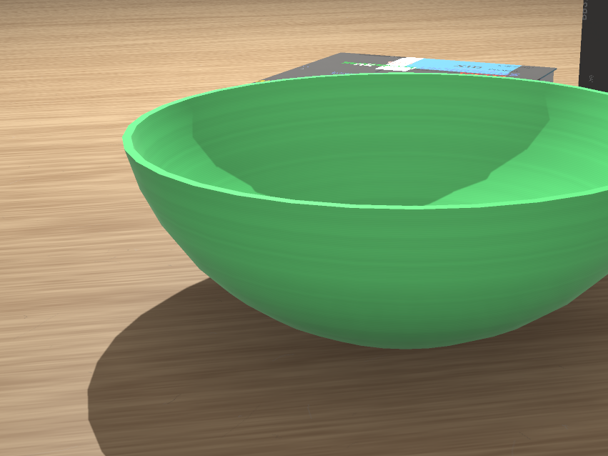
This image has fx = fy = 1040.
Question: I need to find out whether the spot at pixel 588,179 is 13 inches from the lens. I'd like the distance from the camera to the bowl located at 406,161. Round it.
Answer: 18 inches

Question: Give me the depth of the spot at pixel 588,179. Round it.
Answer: 16 inches

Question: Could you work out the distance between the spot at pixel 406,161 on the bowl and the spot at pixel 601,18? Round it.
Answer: 5 inches

